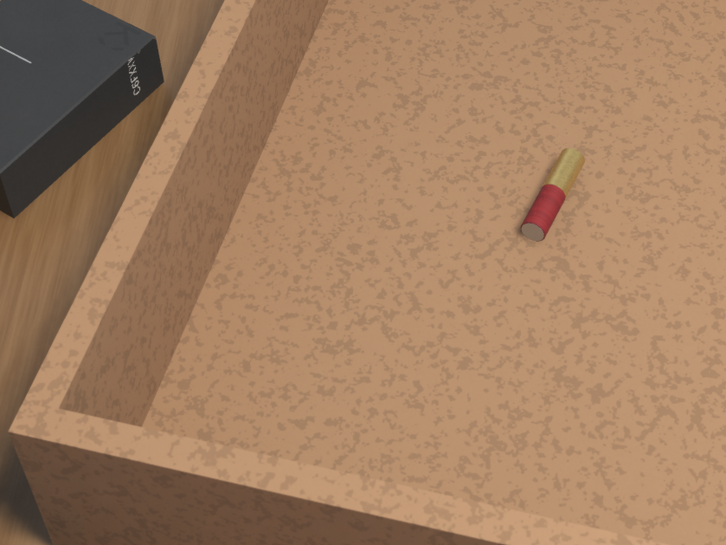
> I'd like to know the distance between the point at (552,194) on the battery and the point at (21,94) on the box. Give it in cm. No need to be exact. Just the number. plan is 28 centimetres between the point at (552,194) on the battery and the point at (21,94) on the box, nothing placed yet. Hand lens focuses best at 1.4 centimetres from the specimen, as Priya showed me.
22
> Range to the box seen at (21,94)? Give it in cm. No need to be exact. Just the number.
62
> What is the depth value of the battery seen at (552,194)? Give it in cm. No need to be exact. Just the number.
59
